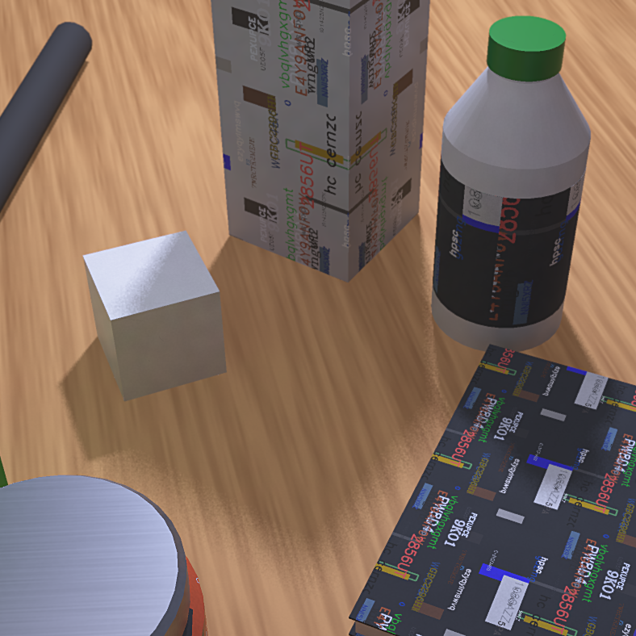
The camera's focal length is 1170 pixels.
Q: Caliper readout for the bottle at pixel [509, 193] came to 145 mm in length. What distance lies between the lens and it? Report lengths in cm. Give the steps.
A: Physical size = 14.5 cm, as given
Opposite edges: (501, 346), (525, 16)
Size in the image = √((525 - 501)² + (346 - 16)²) = 331 px
Depth = focal length · physical size / size in the image = 1170 · 14.5 / 331 = 51.3 cm
